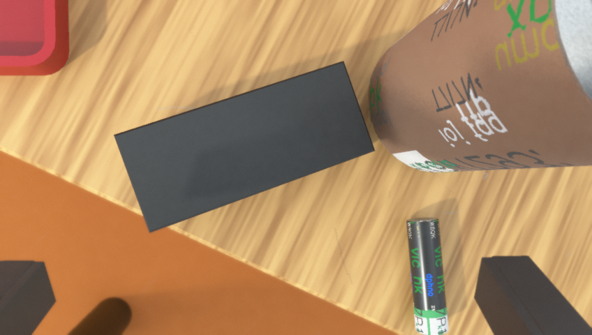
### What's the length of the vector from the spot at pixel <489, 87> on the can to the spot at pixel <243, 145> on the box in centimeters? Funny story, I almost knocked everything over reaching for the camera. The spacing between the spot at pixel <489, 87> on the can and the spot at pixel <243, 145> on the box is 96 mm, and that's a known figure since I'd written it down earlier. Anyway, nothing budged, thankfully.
9.6

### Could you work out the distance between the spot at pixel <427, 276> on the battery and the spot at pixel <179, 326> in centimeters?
115.8

